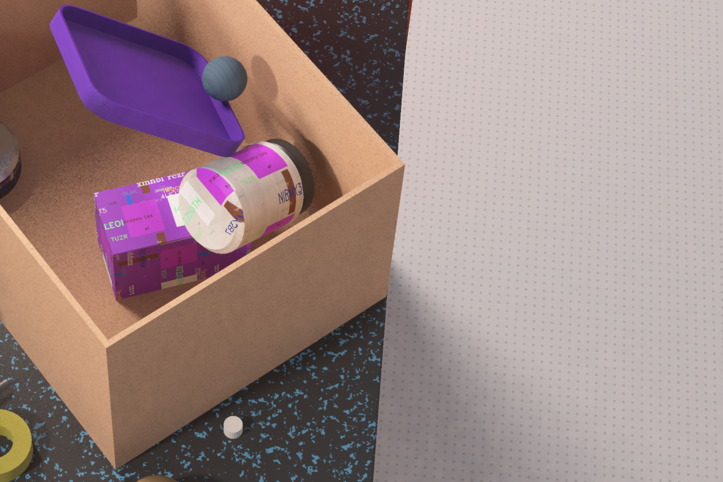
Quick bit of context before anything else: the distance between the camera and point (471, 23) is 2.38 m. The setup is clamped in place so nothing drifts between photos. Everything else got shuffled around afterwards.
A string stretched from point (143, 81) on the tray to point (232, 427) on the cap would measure 0.24 m.
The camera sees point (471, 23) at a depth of 2.38 m.
